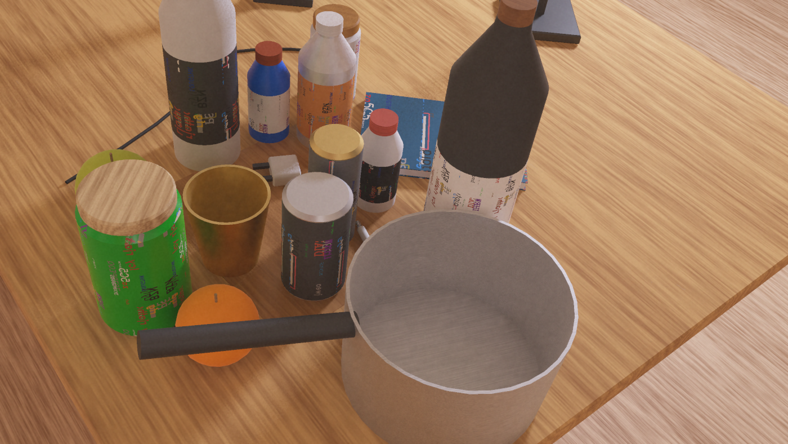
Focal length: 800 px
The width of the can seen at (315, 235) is 6.3cm.
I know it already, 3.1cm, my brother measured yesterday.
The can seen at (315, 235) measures 3.1cm across.
